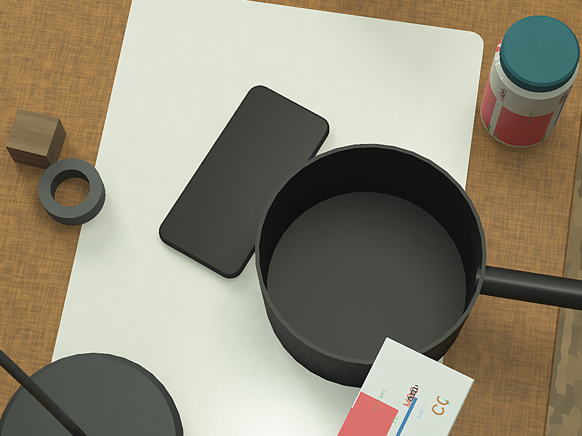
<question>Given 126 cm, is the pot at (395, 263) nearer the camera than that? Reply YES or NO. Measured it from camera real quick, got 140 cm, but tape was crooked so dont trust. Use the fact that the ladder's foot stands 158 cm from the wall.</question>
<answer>YES</answer>
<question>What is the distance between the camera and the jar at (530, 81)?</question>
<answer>102 cm</answer>
